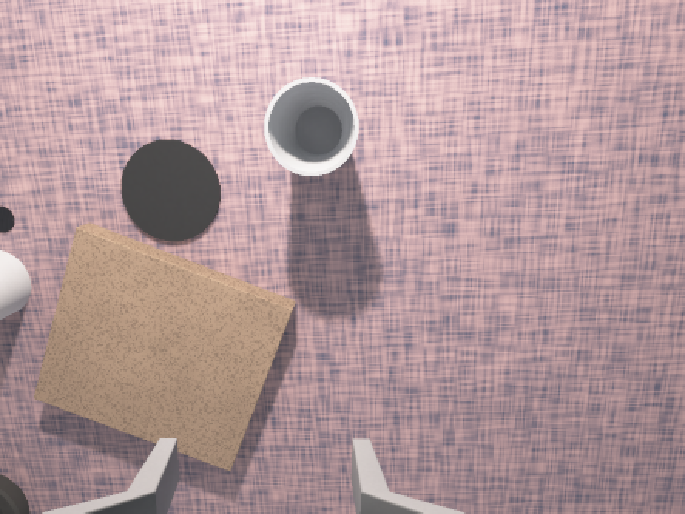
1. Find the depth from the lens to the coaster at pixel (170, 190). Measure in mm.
about 490 mm
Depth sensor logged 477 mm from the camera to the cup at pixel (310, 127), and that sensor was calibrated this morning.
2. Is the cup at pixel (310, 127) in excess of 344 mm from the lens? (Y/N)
Y
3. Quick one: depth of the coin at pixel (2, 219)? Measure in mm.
about 499 mm
